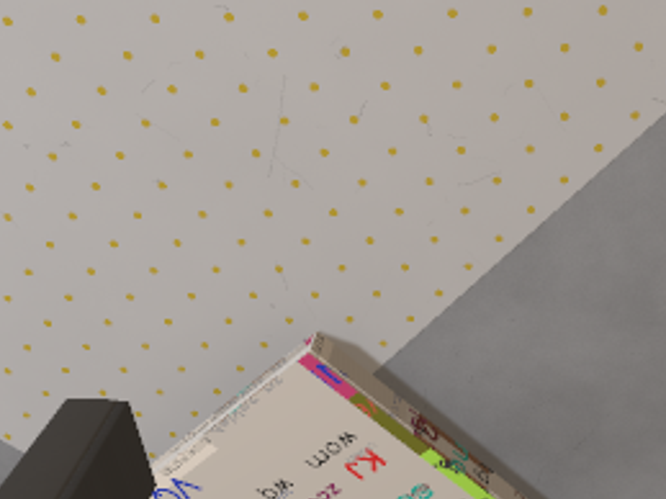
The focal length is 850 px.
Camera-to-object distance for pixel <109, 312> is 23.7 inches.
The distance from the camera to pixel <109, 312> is 23.7 inches.
